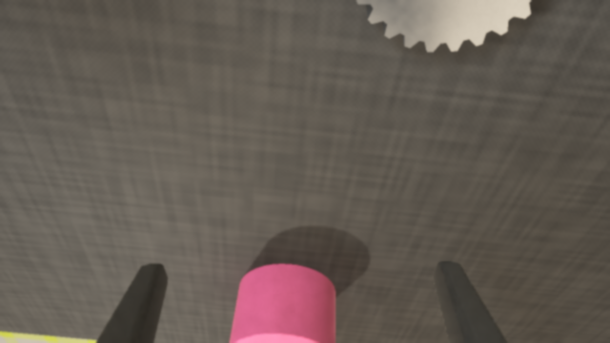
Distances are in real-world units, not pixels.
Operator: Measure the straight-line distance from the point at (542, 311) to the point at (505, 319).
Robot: 20 mm.
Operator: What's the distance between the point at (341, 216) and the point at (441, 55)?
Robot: 84 mm.
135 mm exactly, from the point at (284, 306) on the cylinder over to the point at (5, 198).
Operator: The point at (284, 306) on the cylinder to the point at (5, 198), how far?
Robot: 135 mm.
